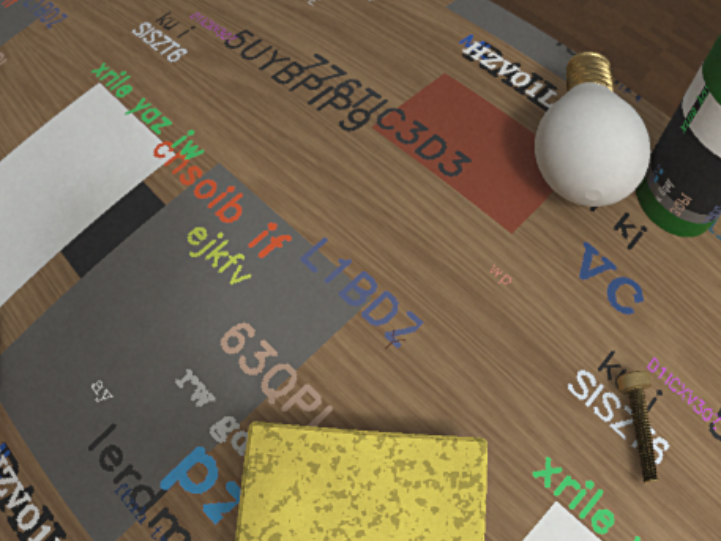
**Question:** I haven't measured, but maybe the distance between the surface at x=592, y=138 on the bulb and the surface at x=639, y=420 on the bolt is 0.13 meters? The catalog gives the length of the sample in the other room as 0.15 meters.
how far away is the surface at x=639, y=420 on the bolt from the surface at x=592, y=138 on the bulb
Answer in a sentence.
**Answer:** I'd say 0.124 meters.

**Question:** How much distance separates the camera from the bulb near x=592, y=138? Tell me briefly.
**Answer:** 0.238 meters from the camera.

